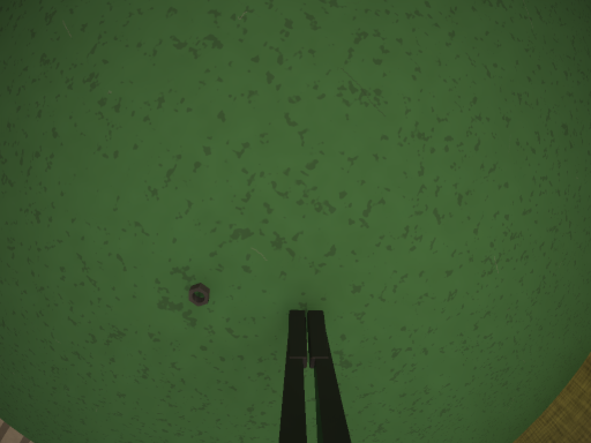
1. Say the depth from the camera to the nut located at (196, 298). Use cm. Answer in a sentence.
The nut located at (196, 298) has a depth from the camera of 13 cm.
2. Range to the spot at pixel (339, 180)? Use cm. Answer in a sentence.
The spot at pixel (339, 180) sits 12.4 cm from the camera.
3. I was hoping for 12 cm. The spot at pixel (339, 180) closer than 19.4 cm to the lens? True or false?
True.
